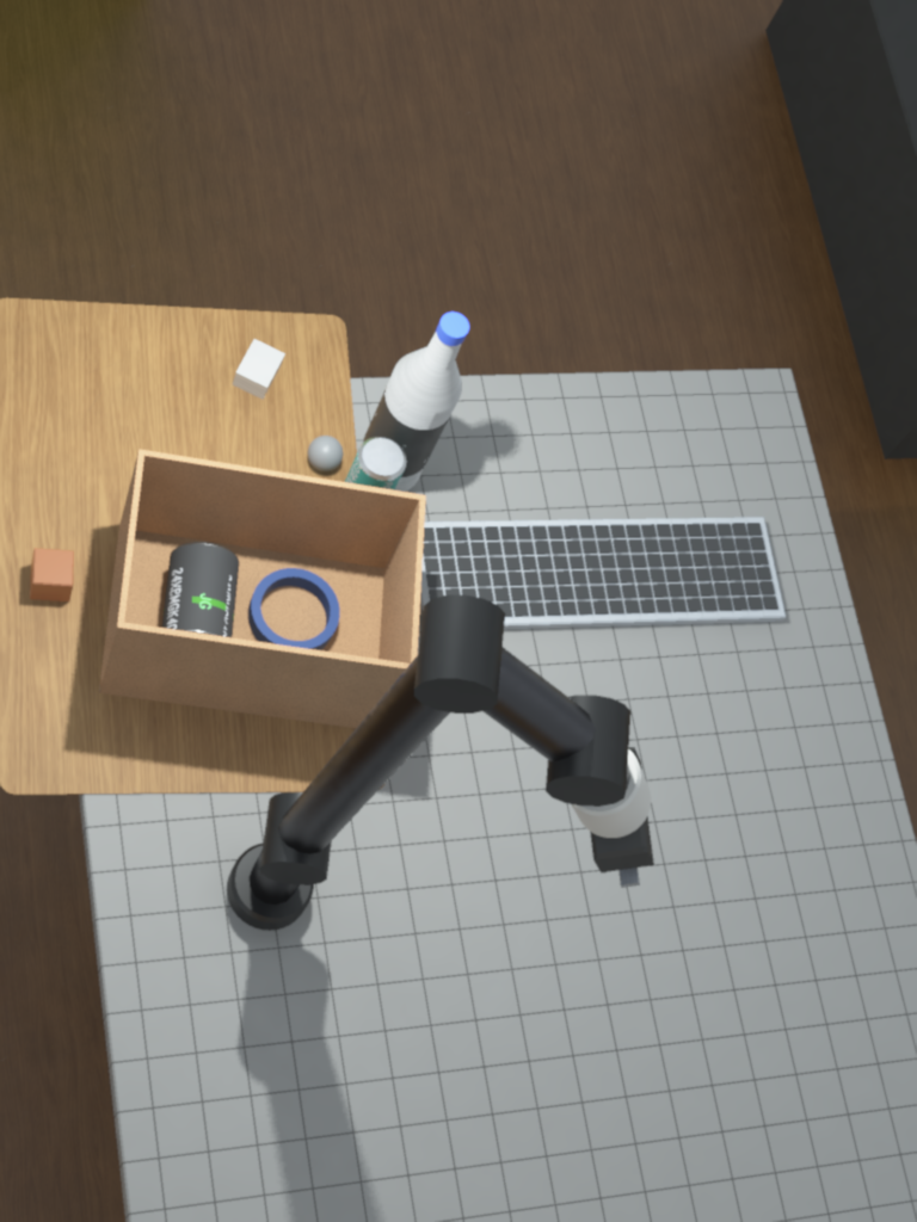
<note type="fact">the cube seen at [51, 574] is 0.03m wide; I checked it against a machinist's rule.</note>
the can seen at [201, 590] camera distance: 1.61m
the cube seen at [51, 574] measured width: 0.03m
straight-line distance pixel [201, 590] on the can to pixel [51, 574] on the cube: 0.11m
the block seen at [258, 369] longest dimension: 0.04m
